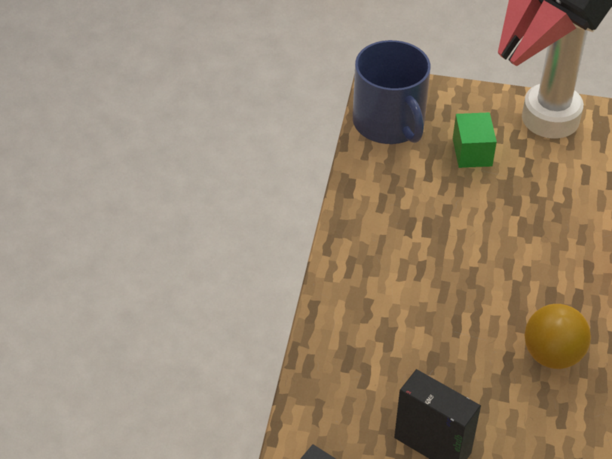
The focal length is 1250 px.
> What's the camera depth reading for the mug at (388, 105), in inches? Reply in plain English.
The camera is 57.8 inches from the mug at (388, 105).
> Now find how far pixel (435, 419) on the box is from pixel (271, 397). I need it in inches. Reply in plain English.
About 39.9 inches.
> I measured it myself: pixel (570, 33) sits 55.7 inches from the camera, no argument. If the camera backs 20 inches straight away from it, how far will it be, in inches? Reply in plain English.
It works out to 75.7 inches.
